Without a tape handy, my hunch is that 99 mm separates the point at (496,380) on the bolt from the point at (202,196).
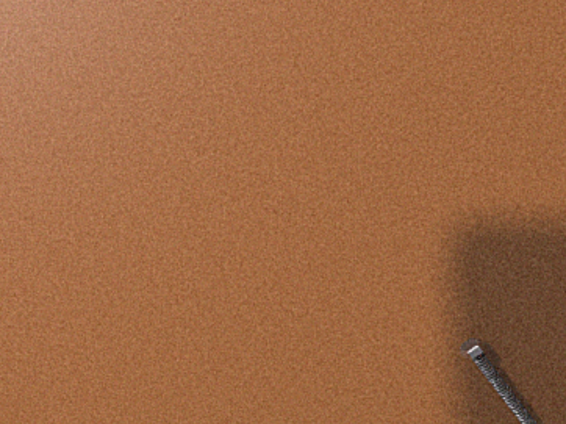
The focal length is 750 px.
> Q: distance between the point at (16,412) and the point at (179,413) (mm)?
That's roughly 37 mm.
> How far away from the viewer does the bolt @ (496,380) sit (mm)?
Roughly 175 mm from the viewpoint.
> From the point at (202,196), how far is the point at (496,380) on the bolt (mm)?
Estimated: 80 mm.
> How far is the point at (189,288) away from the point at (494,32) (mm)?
Close to 83 mm.
